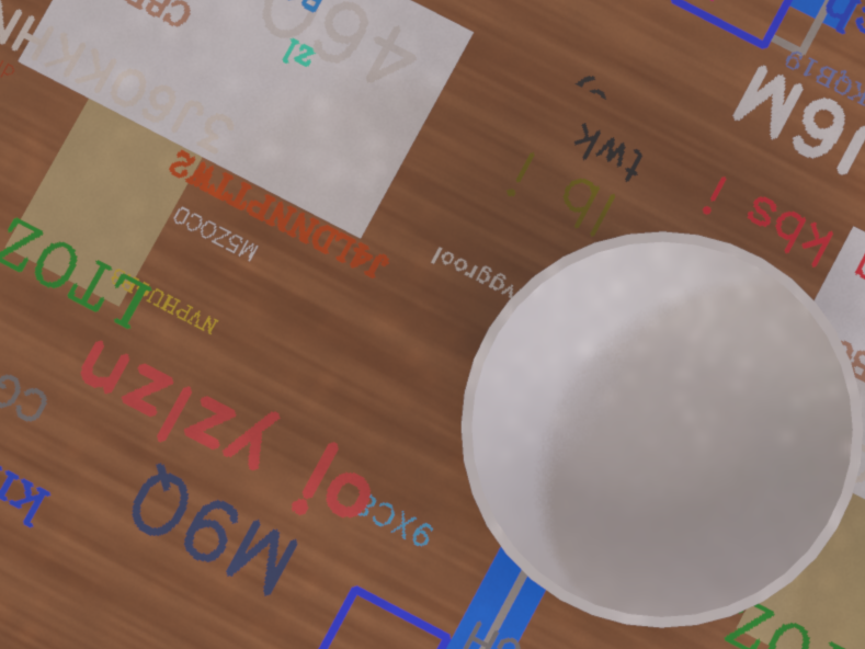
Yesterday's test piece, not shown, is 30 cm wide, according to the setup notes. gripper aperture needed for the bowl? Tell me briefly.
Just about 12 cm.
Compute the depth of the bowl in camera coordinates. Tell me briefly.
Depth: 133 cm.
